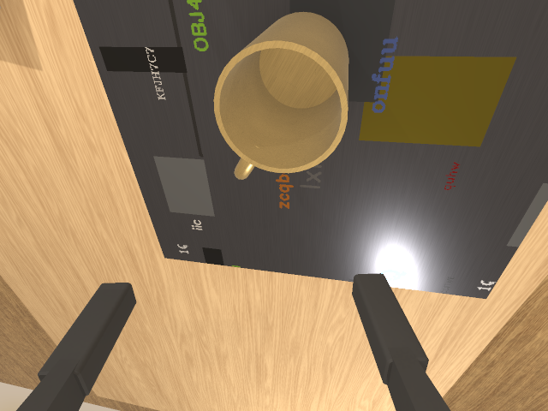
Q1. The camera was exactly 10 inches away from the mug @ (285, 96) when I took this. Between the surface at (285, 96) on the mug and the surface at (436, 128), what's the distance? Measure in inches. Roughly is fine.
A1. approximately 5 inches

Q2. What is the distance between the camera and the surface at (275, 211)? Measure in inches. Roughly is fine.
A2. approximately 13 inches

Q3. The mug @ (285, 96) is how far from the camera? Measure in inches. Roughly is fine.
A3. 10 inches

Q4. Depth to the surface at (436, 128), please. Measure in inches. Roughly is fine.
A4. approximately 10 inches

